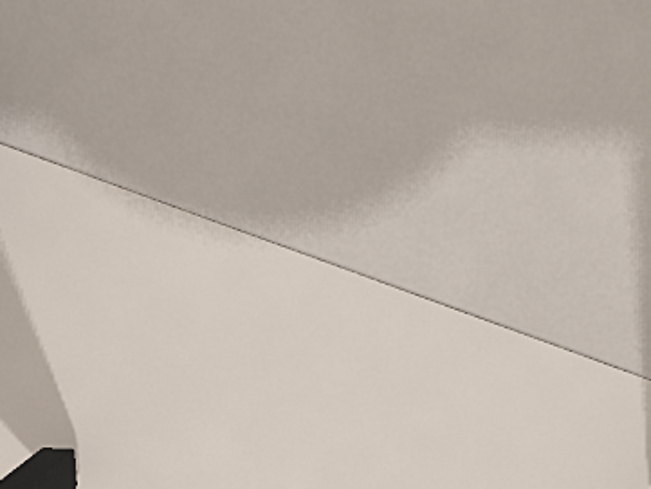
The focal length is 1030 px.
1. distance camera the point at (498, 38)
4.7 inches
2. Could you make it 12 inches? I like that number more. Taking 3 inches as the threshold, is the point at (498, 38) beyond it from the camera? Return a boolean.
true
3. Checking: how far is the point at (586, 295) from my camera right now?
5.1 inches
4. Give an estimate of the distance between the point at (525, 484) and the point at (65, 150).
2.9 inches
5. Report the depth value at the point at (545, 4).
4.6 inches
